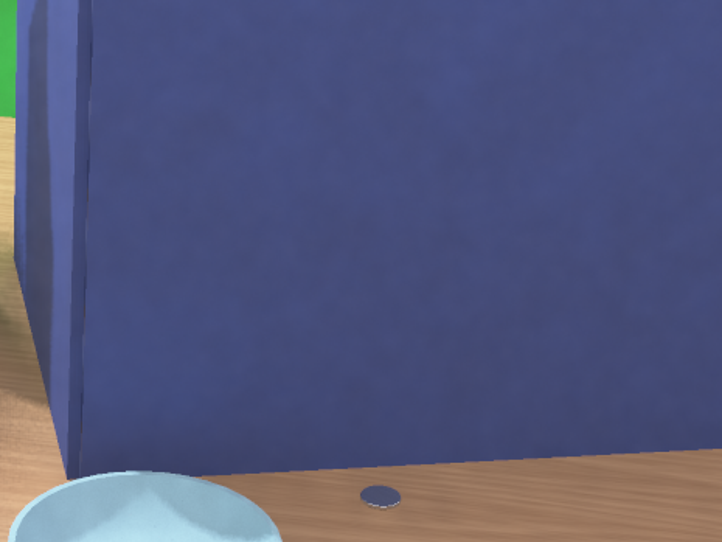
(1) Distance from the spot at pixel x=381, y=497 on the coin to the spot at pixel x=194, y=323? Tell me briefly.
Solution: Looks like 12.1 centimetres.
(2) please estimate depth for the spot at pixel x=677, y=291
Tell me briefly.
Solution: 115.5 centimetres.
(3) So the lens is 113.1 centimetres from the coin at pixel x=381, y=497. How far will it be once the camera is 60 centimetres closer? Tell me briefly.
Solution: That comes to 53.1 centimetres.
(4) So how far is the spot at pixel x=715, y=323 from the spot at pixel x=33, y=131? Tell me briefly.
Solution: 35 centimetres
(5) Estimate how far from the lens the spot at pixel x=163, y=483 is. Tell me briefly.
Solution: Depth: 109.6 centimetres.
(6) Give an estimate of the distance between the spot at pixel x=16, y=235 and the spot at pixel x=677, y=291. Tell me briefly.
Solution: 37.5 centimetres
